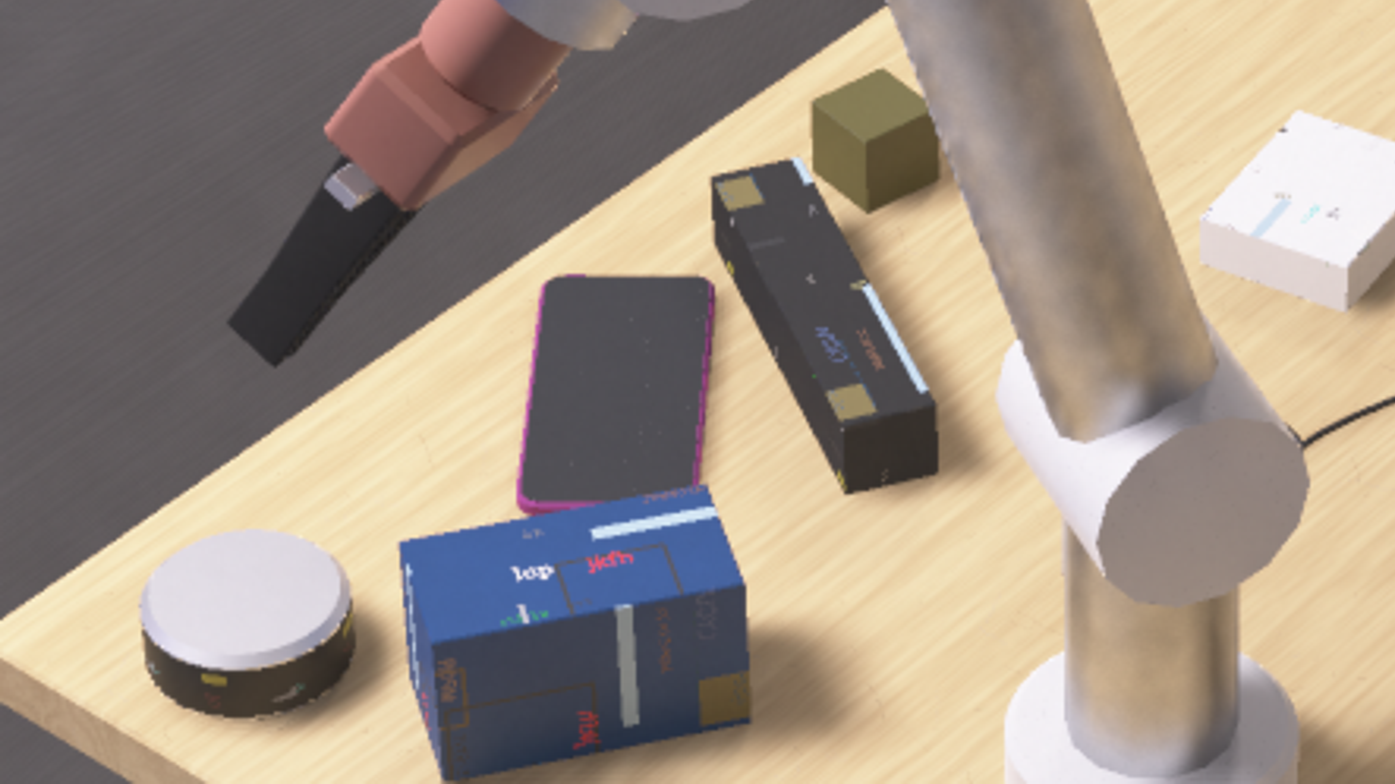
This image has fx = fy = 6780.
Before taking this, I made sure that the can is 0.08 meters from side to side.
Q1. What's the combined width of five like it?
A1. 0.4 meters

